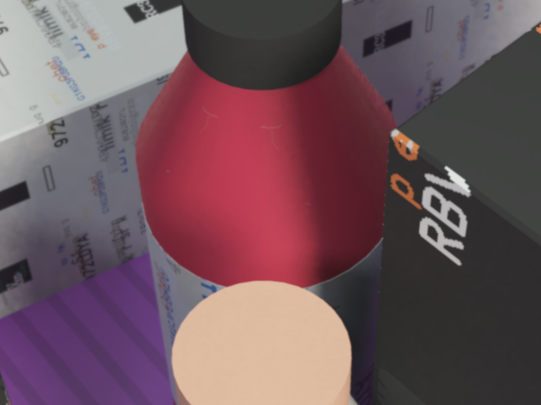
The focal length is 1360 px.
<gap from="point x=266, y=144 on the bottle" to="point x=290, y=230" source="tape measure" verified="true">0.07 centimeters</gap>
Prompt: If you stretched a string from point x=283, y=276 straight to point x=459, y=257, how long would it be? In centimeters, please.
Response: 7 centimeters

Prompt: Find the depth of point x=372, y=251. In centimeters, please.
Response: 29 centimeters

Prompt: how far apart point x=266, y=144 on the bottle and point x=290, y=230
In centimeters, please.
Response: It looks closer to 2 centimeters, so I'd double-check that 0.07 centimeters.

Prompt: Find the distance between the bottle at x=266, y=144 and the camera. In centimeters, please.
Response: 26 centimeters

